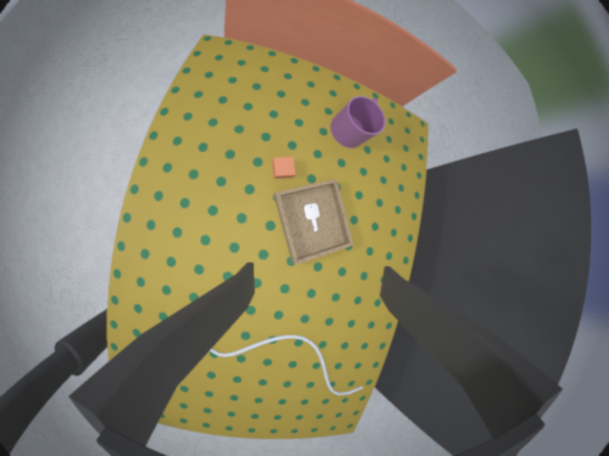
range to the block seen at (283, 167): 39.8 centimeters
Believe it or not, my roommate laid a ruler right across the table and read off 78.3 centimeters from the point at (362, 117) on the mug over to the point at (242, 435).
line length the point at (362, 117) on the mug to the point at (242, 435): 78.3 centimeters
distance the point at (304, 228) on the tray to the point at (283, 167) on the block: 11.7 centimeters
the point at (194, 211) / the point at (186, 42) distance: 126.8 centimeters
